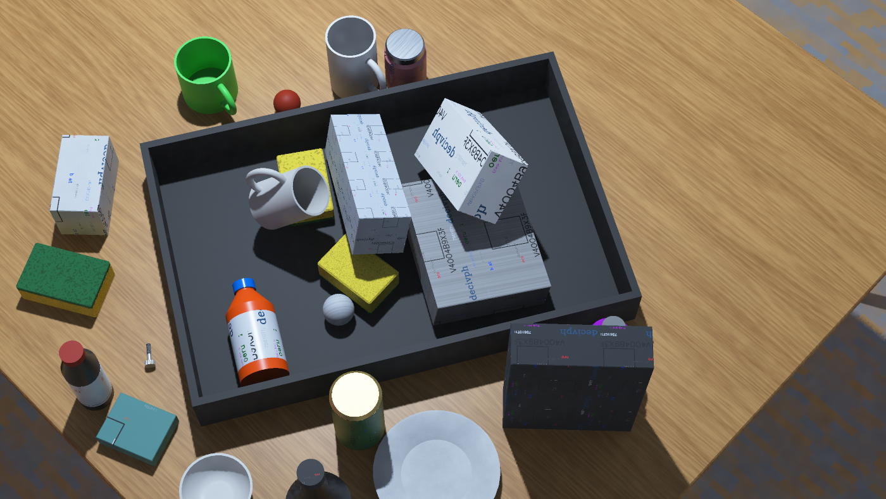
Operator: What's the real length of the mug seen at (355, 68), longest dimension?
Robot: 0.4 feet.
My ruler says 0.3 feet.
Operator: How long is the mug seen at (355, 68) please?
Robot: 0.3 feet.
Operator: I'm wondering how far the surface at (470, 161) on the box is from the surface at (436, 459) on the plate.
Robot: 1 foot.
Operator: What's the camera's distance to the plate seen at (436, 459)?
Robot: 4.9 feet.
